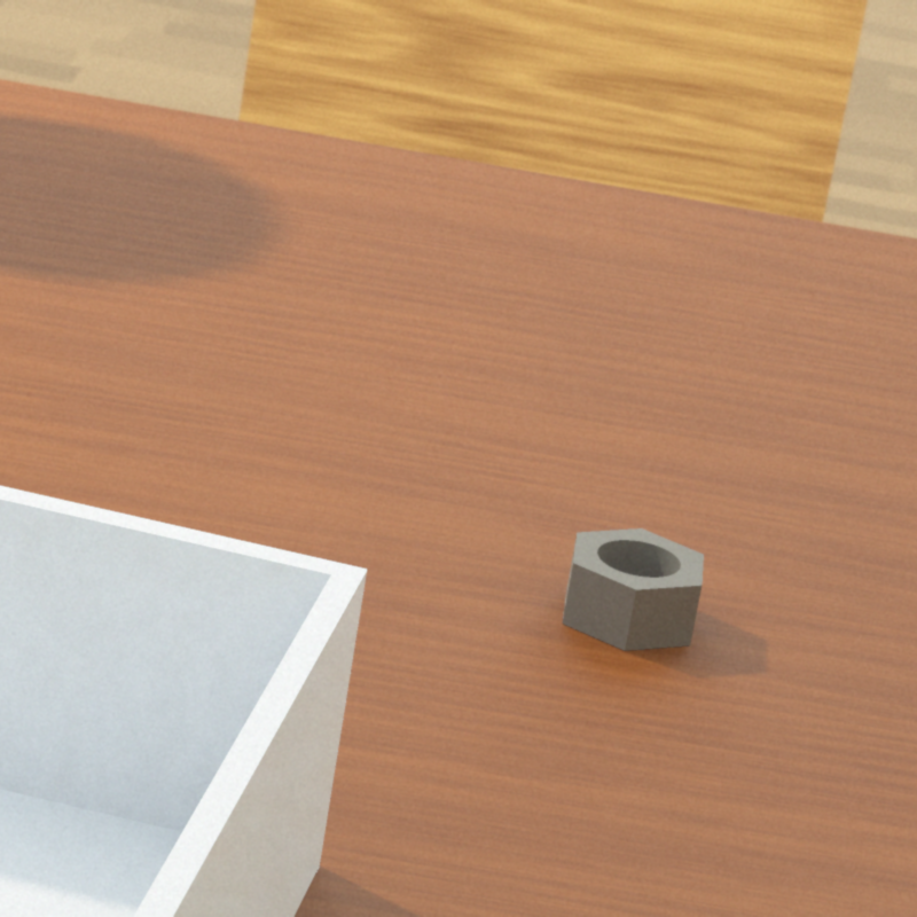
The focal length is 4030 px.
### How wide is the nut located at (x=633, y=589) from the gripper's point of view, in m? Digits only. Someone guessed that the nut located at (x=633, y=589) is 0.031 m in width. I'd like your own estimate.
0.026

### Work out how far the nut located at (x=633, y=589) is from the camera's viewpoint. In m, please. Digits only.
0.783

